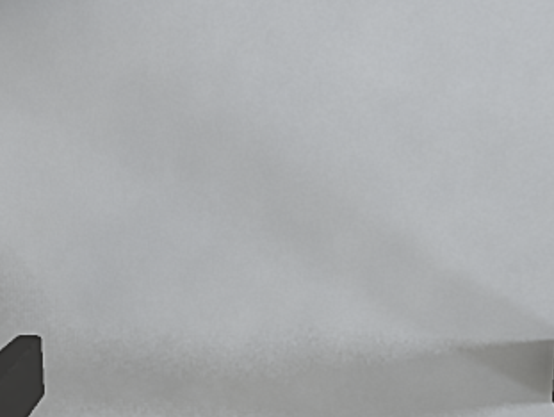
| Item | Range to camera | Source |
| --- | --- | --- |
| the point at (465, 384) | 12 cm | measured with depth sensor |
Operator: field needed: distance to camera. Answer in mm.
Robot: 120 millimeters
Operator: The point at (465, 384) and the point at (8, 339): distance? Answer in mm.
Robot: 91 millimeters
